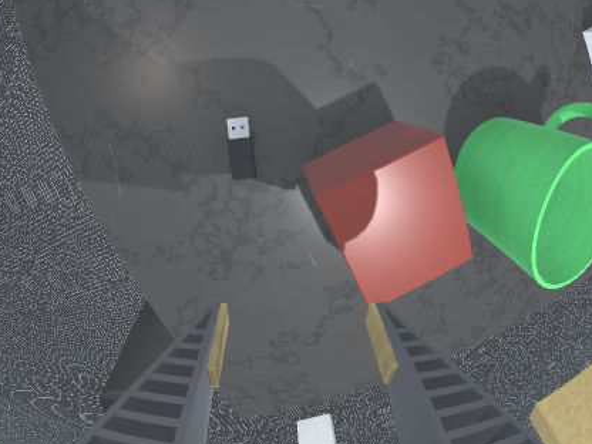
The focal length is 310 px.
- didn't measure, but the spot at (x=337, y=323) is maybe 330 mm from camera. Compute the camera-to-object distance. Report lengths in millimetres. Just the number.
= 244
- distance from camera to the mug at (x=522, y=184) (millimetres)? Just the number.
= 133
